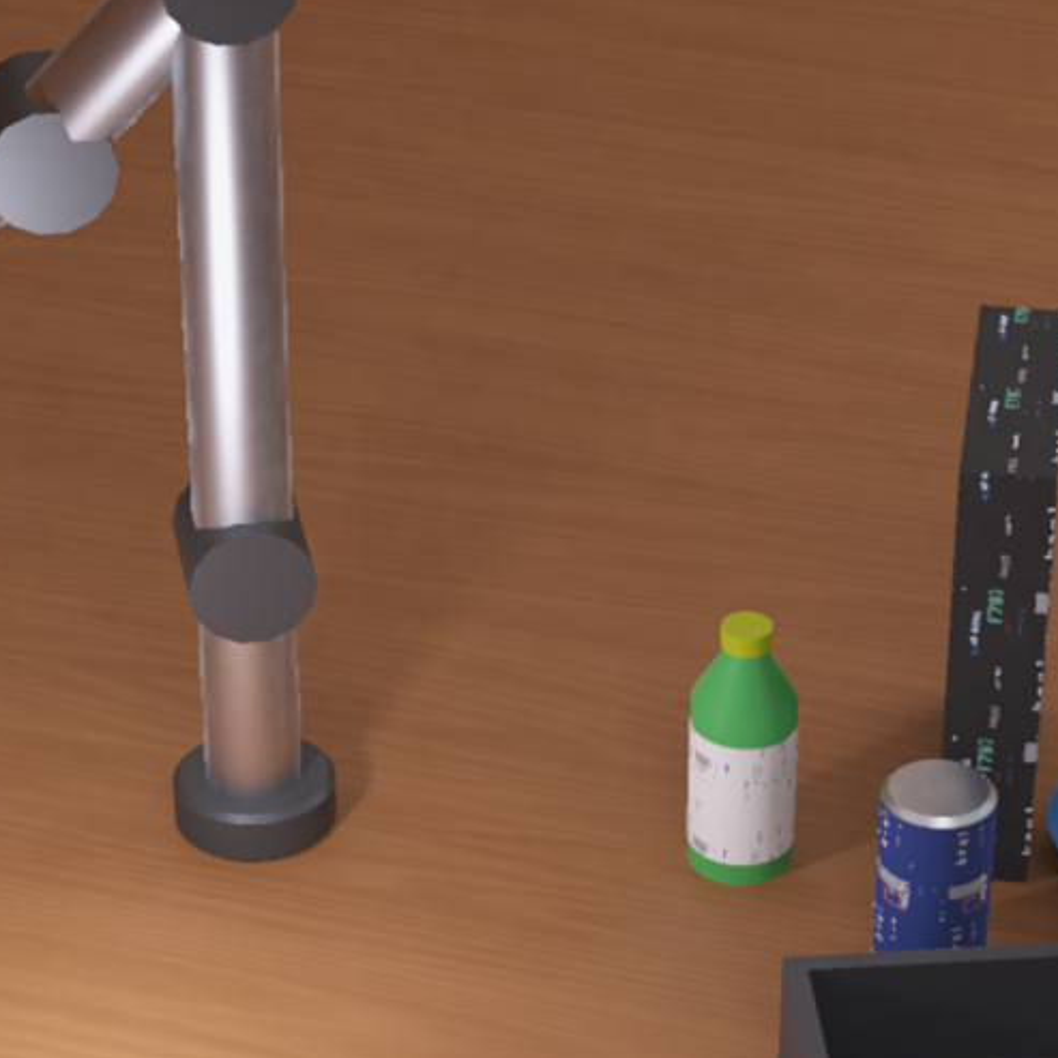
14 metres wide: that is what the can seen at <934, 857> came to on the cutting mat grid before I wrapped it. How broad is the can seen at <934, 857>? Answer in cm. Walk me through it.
14 metres can't be right, so I'll go by the picture.
Distance ≈ 246.6 cm
Edge pixels: (879, 854), (993, 860)
Size in pixels = √((993 − 879)² + (860 − 854)²) = 114 px
Focal length ≈ 4340 px
True size = distance × size in pixels ÷ focal length = 246.6 × 114 ÷ 4340 = 6.5 cm
